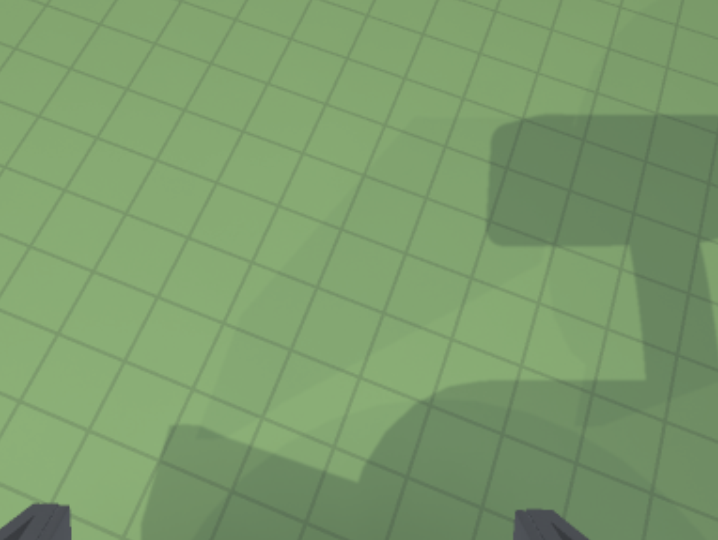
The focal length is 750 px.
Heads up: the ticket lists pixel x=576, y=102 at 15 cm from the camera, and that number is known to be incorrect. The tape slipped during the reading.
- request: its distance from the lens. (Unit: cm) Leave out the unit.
19.8
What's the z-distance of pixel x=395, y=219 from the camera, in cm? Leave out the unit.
17.8
